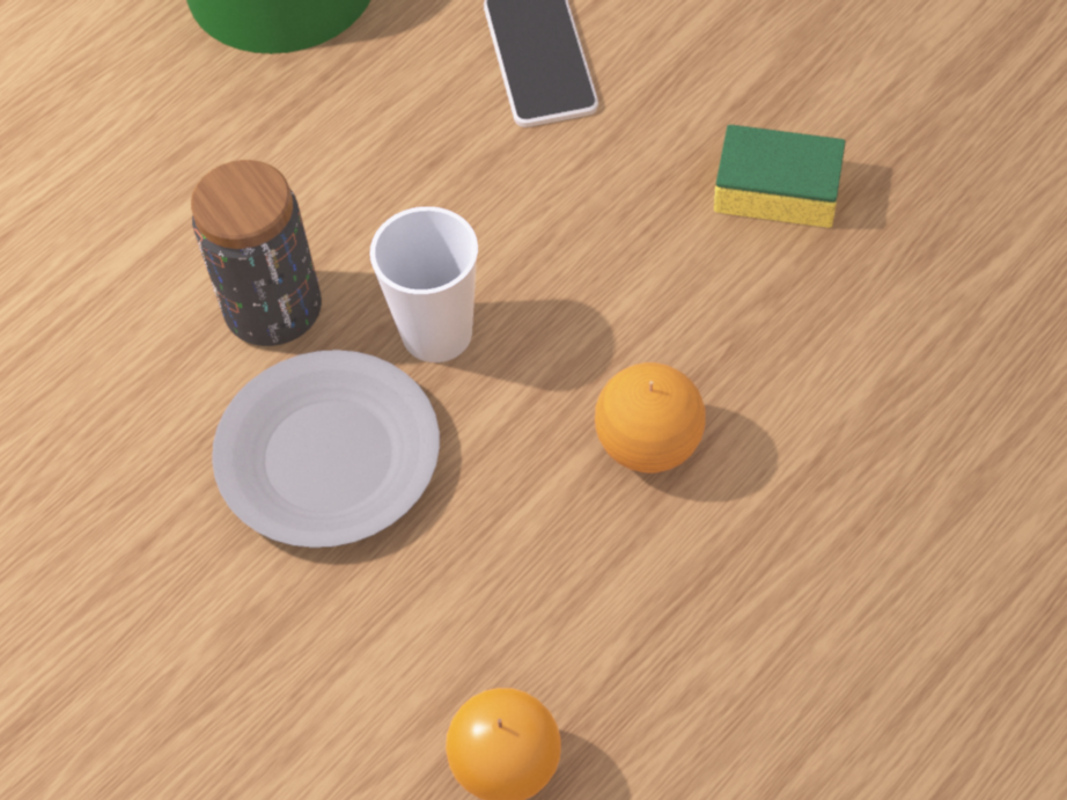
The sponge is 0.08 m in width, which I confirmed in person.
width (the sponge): 0.08 m
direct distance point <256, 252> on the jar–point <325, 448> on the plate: 0.13 m
